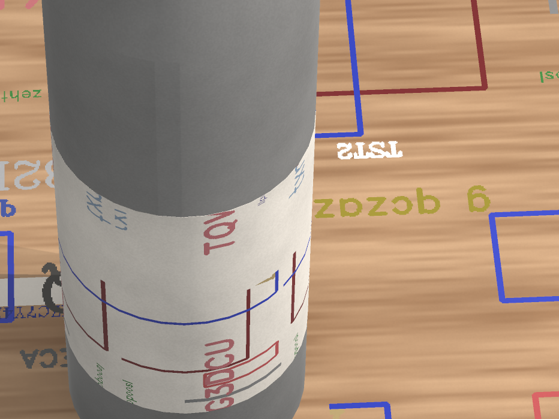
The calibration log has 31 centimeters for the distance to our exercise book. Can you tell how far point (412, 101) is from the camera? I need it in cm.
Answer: roughly 121.2 centimeters
